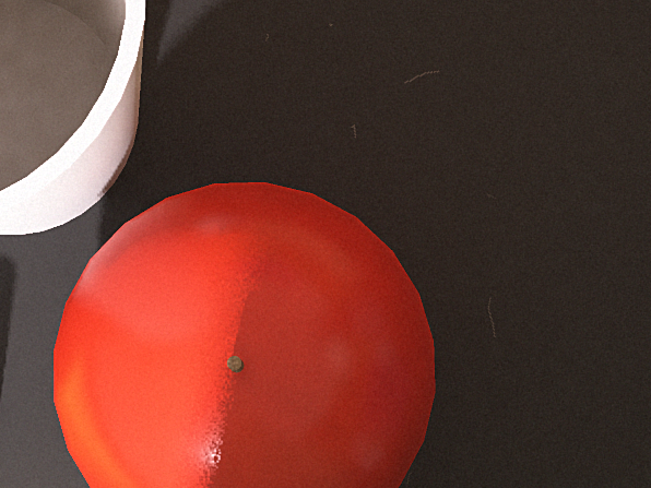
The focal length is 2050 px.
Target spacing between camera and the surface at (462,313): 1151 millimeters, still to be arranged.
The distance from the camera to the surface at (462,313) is 432 millimeters.
